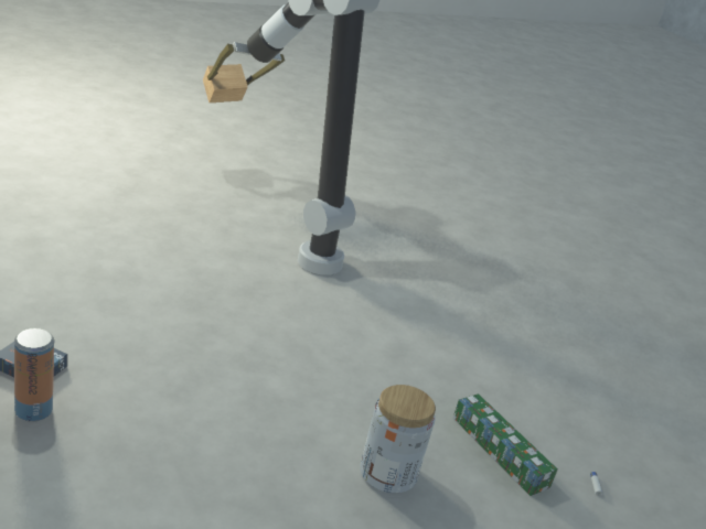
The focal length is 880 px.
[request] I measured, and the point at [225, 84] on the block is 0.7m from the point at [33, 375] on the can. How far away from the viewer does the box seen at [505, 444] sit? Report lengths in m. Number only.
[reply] 1.09
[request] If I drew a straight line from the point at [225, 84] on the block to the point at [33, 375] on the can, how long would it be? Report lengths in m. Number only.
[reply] 0.7
